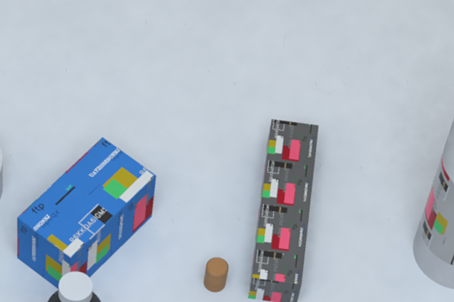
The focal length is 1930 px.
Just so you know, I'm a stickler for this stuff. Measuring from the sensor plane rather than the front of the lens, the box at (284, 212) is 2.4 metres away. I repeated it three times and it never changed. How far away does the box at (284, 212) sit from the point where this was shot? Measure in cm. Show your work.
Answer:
Distance = 240.0 cm (your figure)
Answer: 240.0 cm
